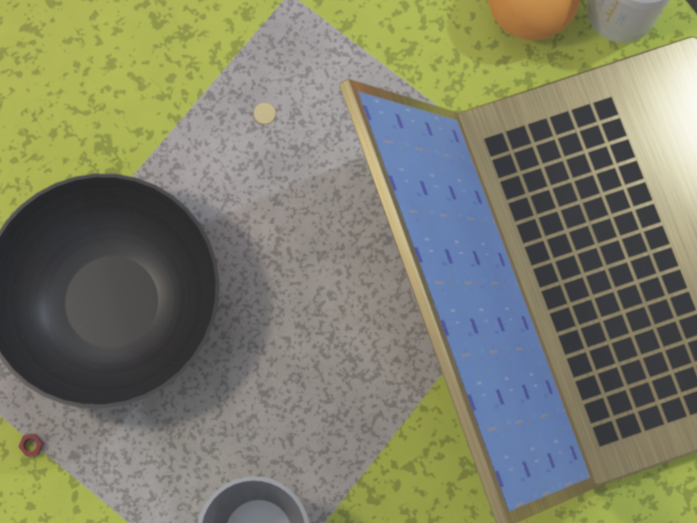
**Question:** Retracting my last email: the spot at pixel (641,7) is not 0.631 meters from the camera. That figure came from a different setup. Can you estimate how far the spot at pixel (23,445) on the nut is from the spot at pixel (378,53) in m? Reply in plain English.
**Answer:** I get 0.429 meters.

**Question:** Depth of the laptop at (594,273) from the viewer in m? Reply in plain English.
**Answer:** I'd say 1.067 meters.

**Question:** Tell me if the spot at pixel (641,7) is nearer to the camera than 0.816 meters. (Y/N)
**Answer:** N.

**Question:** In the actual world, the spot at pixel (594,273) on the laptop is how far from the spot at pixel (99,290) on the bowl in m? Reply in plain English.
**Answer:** I'd say 0.396 meters.

